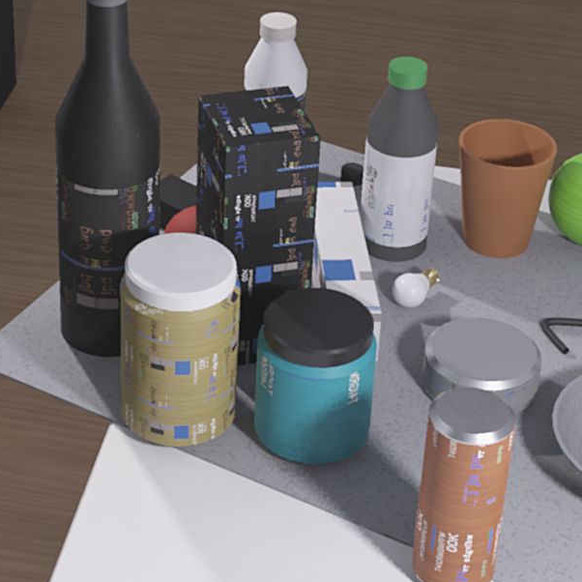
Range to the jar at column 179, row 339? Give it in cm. about 118 cm
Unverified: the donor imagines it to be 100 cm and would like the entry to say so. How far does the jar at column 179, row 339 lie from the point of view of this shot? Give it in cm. about 118 cm
